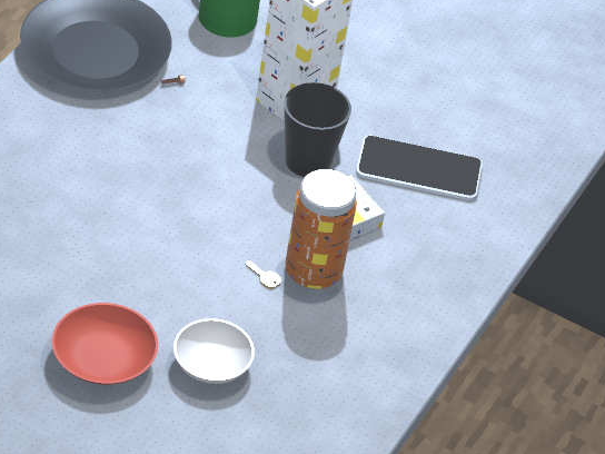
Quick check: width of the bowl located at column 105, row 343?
0.12 m
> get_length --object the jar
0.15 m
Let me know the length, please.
0.15 m
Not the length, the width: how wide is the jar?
0.07 m
